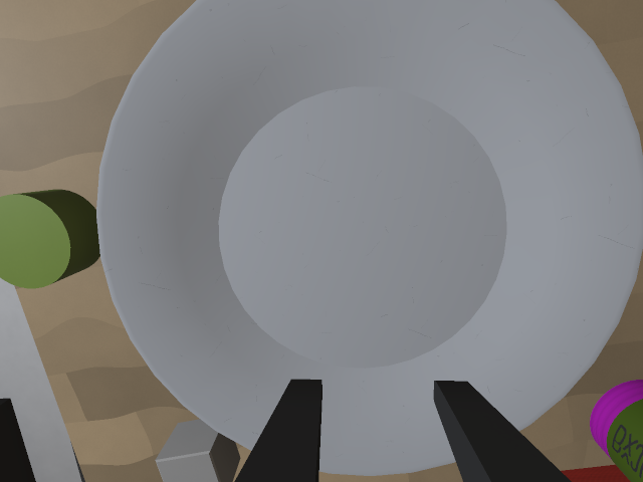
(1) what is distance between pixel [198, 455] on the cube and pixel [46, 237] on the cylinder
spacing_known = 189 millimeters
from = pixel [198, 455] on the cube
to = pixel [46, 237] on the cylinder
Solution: 189 millimeters.
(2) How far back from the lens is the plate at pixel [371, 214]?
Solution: About 282 millimeters.
